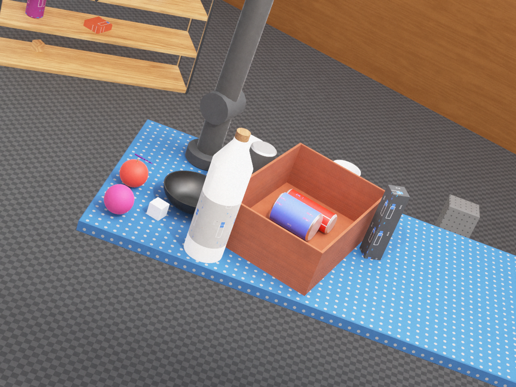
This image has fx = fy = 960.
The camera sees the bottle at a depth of 2 metres.
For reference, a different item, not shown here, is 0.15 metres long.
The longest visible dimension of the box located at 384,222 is 0.2 metres.
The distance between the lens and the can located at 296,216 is 2.2 metres.
